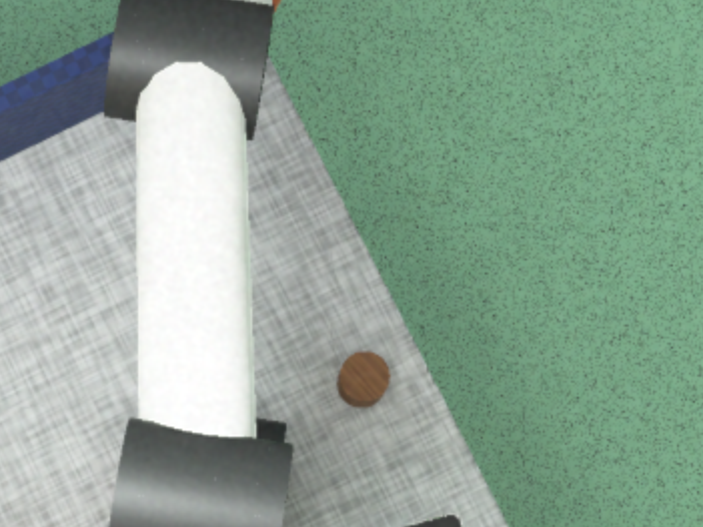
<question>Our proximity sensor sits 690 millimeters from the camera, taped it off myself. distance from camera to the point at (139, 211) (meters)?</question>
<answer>2.13</answer>
